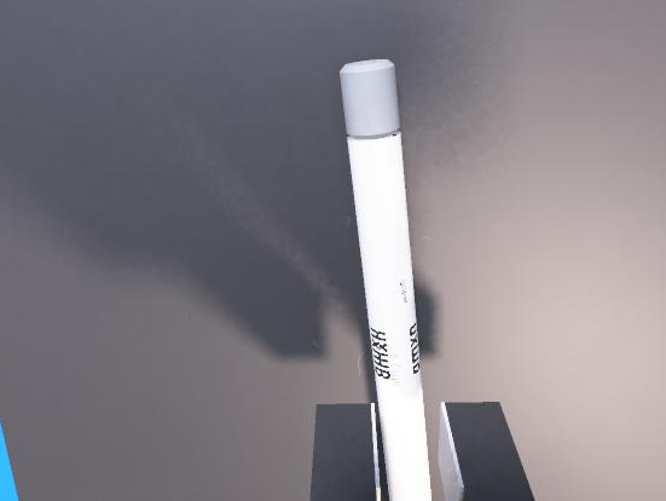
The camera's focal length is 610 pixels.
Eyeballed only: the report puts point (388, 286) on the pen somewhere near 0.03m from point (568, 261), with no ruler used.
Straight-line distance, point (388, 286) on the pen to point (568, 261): 0.04m.
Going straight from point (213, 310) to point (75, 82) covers 0.05m.
